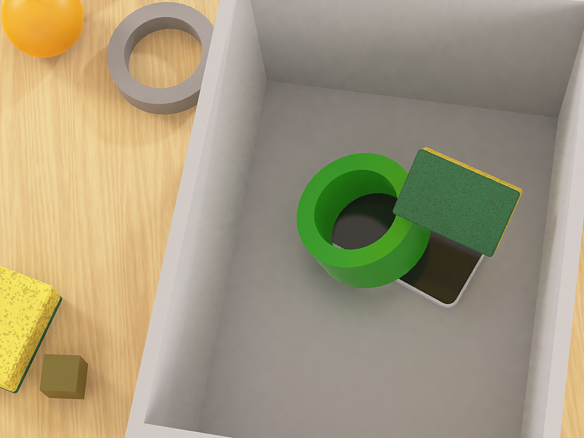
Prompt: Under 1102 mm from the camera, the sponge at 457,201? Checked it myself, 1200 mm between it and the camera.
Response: No.

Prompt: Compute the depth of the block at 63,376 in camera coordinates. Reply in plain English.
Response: The camera sees the block at 63,376 at a depth of 1283 mm.

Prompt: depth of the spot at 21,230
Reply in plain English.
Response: Relative to the camera, the spot at 21,230 sits at a depth of 1379 mm.

